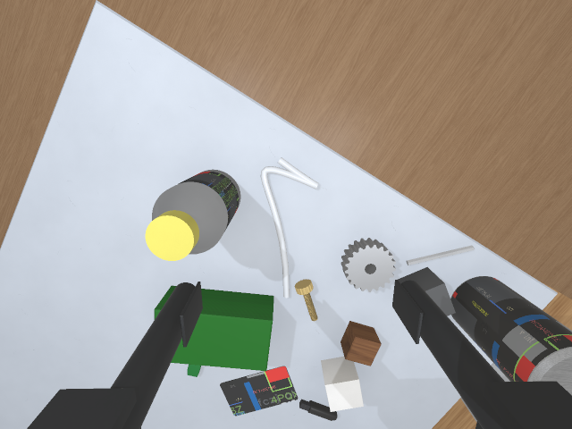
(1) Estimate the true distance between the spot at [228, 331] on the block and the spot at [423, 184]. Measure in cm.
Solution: roughly 93.1 cm
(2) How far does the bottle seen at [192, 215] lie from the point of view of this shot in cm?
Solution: roughly 20.1 cm
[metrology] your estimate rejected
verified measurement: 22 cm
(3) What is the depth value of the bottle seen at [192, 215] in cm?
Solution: 22 cm
